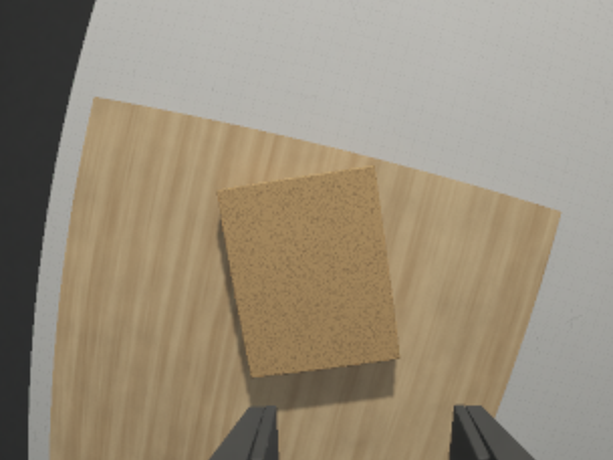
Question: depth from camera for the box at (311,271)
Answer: Approx. 13 inches.

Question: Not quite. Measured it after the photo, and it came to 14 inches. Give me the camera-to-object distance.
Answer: 14 inches.

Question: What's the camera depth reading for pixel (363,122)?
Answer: Approx. 14 inches.

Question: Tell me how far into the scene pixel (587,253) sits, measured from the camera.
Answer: Approx. 14 inches.

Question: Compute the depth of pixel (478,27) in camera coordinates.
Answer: Approx. 14 inches.

